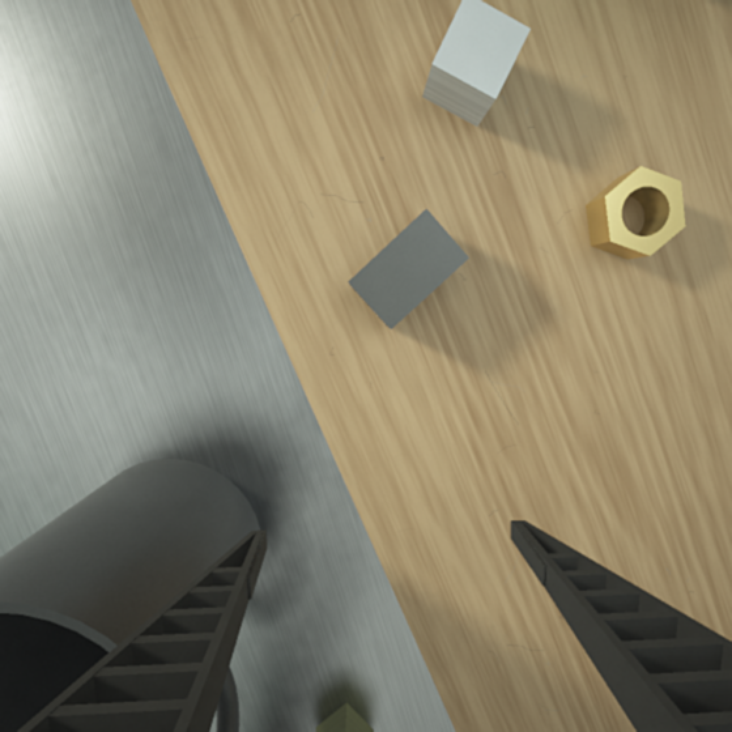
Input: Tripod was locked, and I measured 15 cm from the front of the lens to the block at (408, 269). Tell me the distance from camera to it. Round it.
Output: The depth is 15 cm.
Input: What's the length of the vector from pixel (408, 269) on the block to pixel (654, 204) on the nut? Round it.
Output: I get 9 cm.
